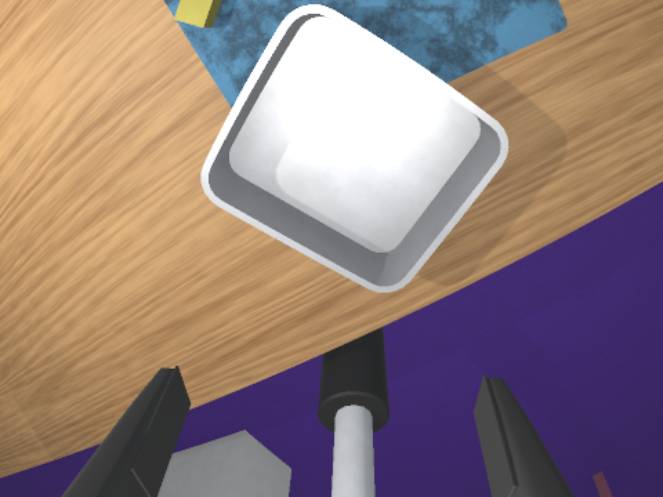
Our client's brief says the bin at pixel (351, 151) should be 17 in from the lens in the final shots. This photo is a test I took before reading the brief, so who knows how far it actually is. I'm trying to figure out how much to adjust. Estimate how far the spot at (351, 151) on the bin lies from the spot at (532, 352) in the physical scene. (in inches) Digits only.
50.6

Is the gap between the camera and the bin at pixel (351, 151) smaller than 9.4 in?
No

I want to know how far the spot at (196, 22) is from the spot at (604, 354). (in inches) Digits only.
65

